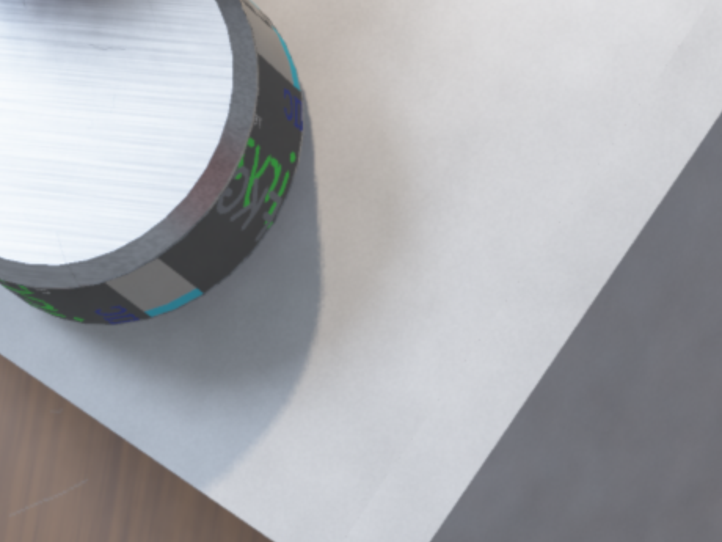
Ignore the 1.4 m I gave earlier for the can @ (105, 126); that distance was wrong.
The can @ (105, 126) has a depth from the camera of 0.97 m.
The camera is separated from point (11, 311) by 1.01 m.
